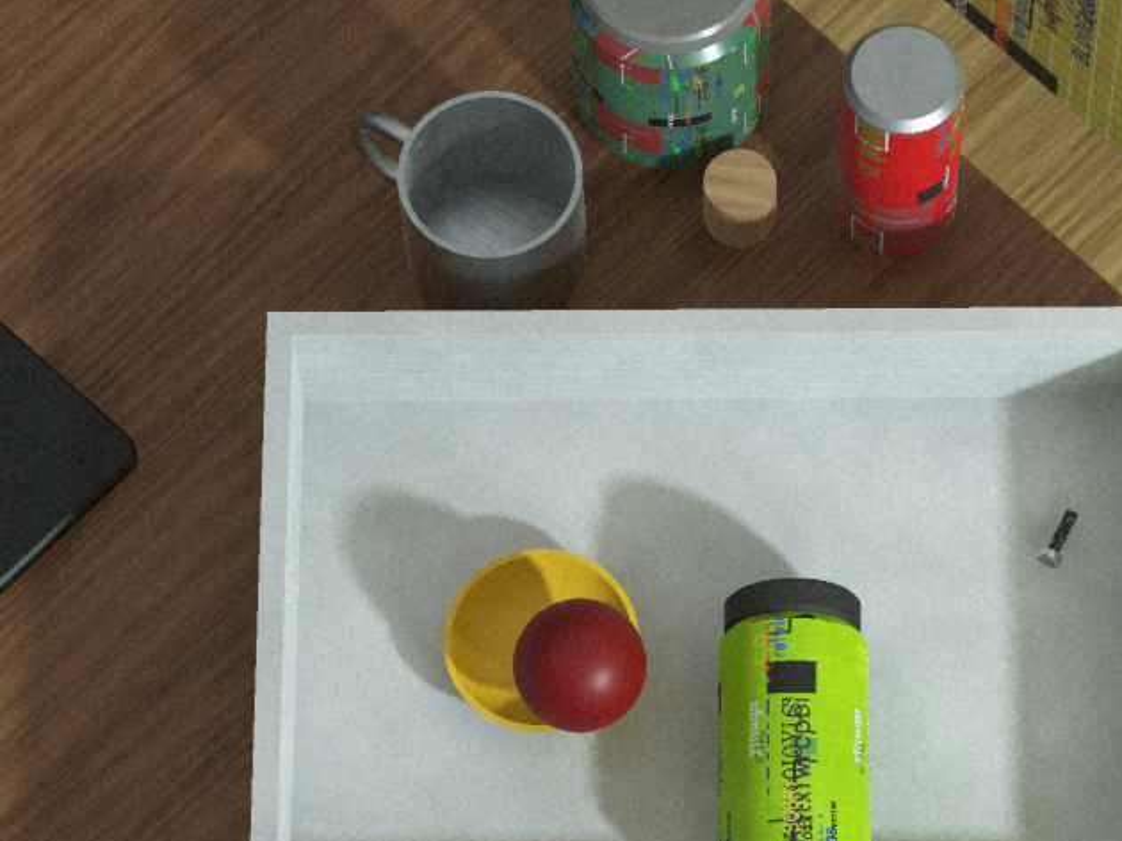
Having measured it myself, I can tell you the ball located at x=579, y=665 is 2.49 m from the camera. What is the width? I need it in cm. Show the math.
Depth ~ 249.0 cm (given)
Endpoints: (513, 665), (645, 665)
Span in pixels = 645 - 513 = 132 px
Focal length ~ 5910 px
Physical span = depth * span in pixels / focal length = 249.0 * 132 / 5910 = 5.6 cm
